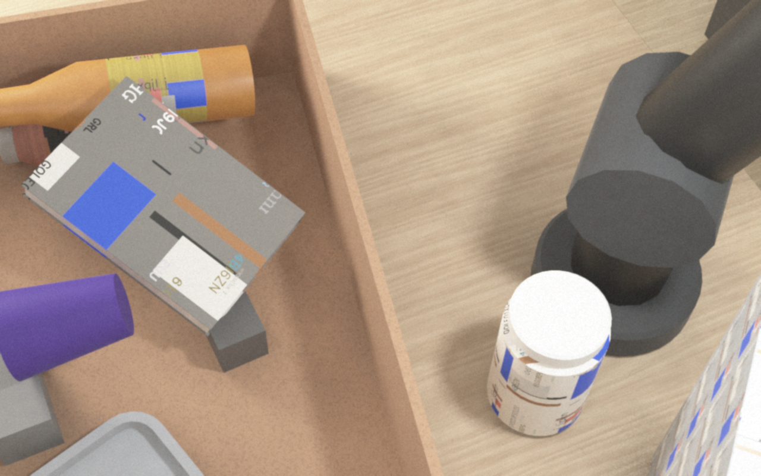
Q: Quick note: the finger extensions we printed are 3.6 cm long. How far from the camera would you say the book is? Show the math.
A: Actual size ≈ 17.7 cm
Edge pixels: (71, 133), (257, 275)
Apparent size = √((257 − 71)² + (275 − 133)²) = 234 px
Focal length ≈ 1100 px
Depth = focal length × actual size ÷ apparent size = 1100 × 17.7 ÷ 234 = 83.2 cm
